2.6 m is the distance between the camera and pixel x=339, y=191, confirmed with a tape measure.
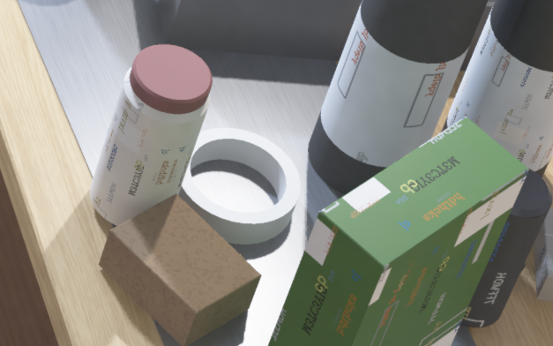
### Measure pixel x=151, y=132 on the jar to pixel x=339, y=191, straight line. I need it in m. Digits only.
0.22

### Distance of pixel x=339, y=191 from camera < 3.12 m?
yes

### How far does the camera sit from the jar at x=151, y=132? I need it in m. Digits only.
2.44

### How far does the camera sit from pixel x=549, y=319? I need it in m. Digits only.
2.57

